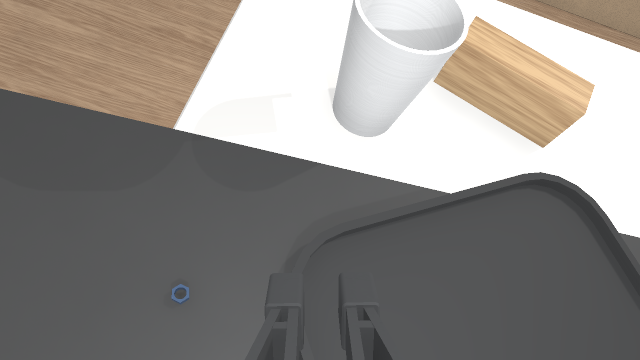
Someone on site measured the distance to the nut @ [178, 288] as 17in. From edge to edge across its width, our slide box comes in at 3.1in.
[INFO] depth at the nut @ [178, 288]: 17in
